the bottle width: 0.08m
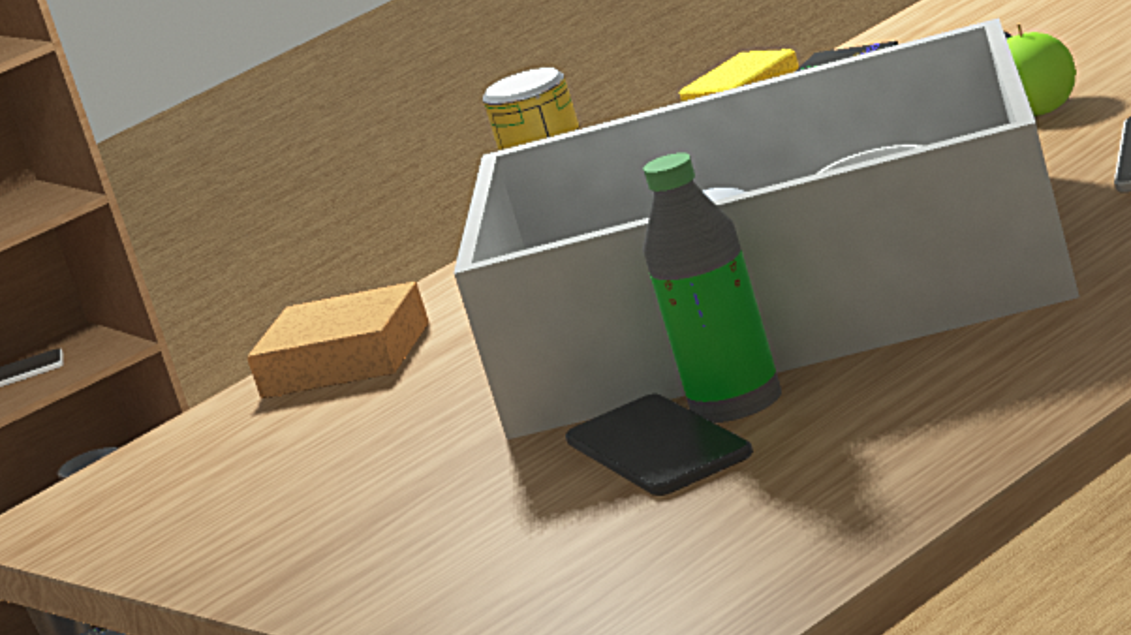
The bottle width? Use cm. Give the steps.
Actual span ≈ 8.0 cm, as given
Answer: 8.0 cm
